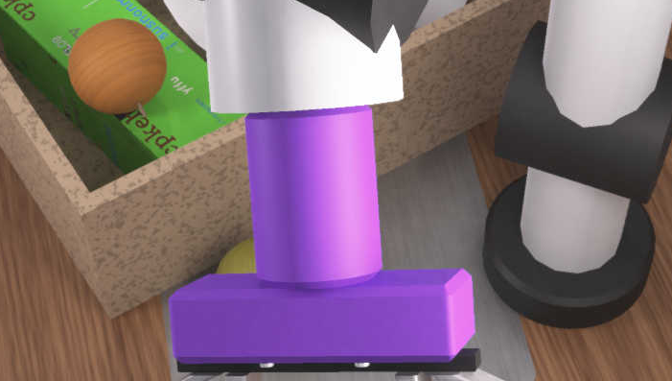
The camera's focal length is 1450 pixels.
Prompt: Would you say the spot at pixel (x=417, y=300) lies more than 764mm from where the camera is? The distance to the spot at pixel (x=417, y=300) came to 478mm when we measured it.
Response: no

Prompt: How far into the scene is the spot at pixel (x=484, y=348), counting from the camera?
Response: 946mm

